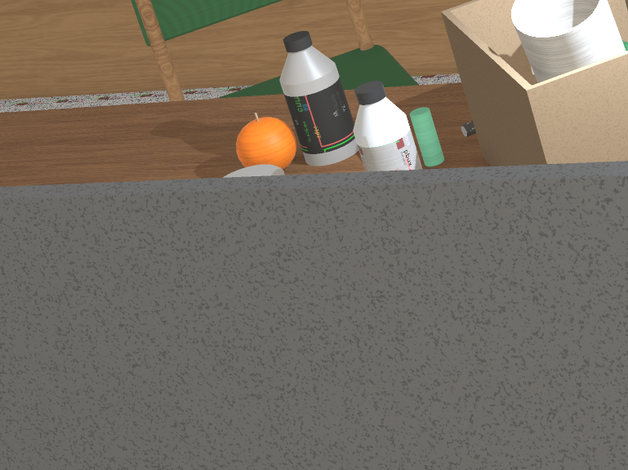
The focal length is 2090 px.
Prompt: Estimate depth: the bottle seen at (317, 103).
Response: around 2.3 m

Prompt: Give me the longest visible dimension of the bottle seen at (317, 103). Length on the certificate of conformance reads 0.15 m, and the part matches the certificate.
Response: 0.15 m

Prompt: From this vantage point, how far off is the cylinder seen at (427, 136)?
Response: around 2.19 m

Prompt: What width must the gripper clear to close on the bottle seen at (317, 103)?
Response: around 0.06 m

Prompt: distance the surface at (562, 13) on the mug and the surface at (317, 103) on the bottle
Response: around 0.37 m

